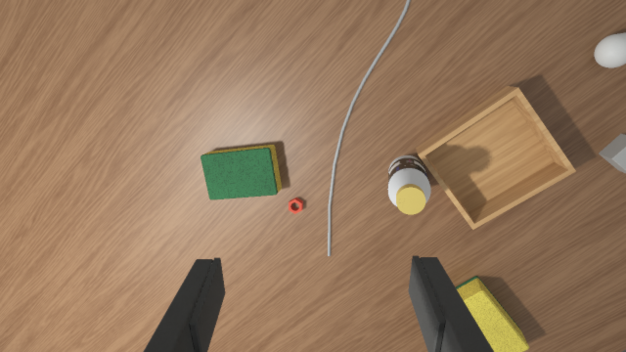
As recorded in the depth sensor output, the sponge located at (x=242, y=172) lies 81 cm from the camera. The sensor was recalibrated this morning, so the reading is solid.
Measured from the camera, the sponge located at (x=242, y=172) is 81 cm away.
